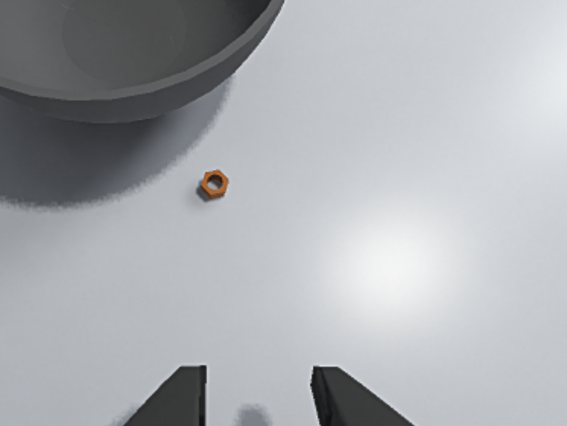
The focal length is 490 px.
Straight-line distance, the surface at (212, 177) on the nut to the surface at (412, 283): 87 mm.
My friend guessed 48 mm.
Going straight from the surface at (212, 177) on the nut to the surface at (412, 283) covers 87 mm.
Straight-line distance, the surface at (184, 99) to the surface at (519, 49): 157 mm.
